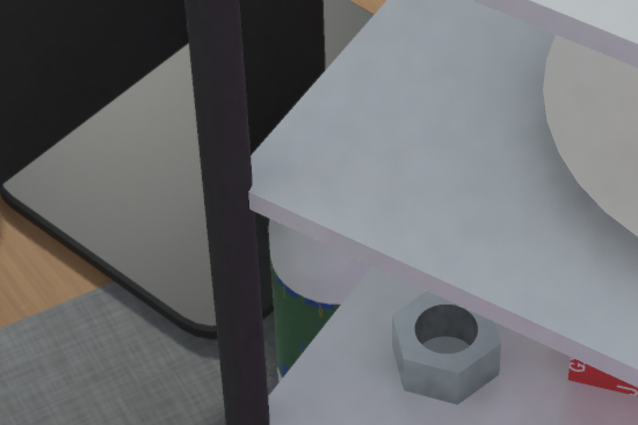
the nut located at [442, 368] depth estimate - 34 inches
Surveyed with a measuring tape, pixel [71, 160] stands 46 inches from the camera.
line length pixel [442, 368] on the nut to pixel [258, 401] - 2.9 inches
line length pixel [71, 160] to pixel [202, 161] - 16.2 inches
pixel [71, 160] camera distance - 46 inches
